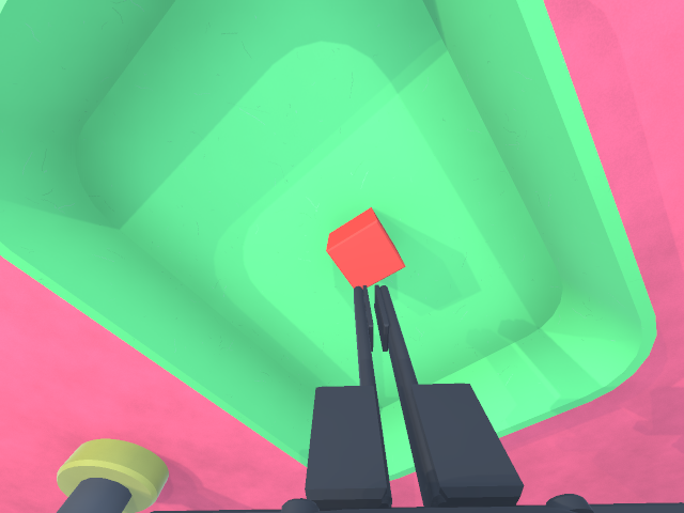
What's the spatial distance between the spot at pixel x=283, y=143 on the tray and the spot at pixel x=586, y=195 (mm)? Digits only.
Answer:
131
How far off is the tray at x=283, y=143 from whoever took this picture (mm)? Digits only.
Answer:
126
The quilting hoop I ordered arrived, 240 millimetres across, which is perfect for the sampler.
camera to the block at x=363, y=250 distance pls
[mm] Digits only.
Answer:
118
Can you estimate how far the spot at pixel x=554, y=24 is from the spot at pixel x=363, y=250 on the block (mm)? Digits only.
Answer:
131
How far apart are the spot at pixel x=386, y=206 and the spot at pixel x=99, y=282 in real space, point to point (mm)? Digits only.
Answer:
151
